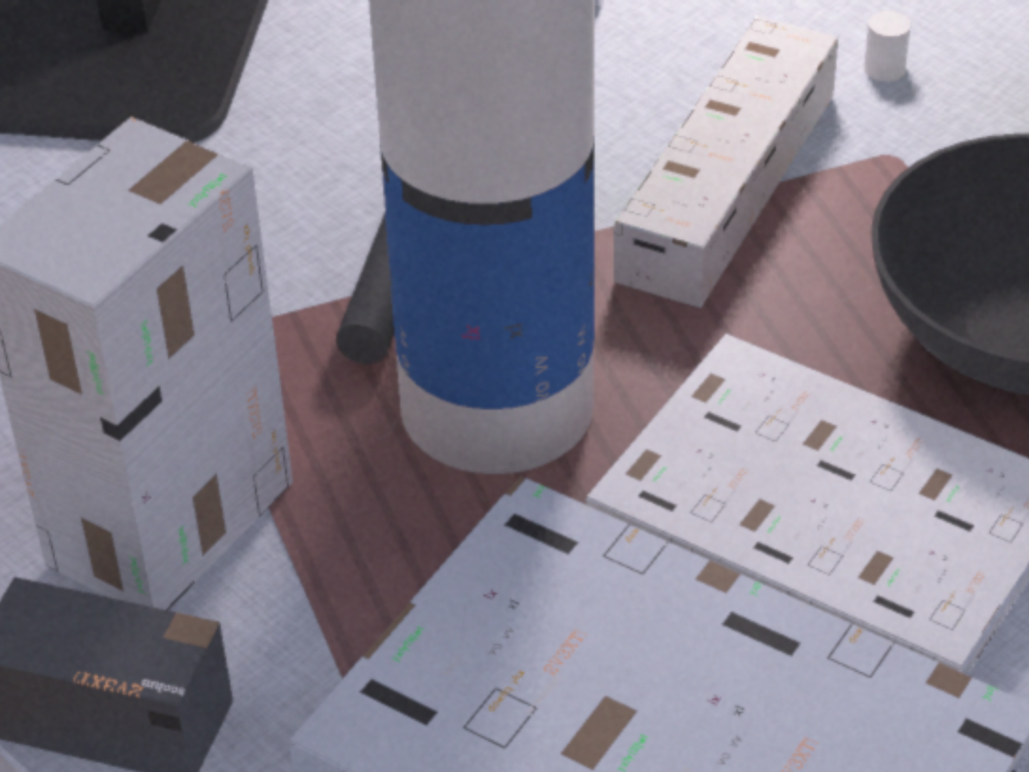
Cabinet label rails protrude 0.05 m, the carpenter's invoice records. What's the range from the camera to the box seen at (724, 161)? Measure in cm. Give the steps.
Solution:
True size ≈ 5.6 cm
Endpoints: (677, 128), (773, 188)
Size in the image = √((773 - 677)² + (188 - 128)²) = 113 px
Focal length ≈ 2400 px
Depth = focal length × true size / size in the image = 2400 × 5.6 / 113 = 118.9 cm
